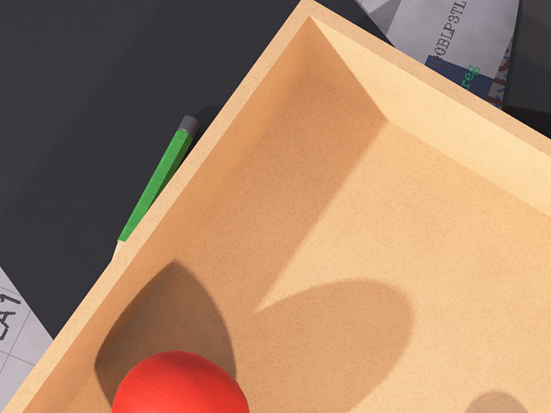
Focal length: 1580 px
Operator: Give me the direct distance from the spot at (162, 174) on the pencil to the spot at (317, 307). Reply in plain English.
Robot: I get 11.2 cm.
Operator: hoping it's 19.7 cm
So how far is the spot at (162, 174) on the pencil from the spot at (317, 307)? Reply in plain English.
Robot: Somewhere around 11.2 cm.
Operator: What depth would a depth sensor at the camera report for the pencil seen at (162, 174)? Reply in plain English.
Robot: It's 86.1 cm away.
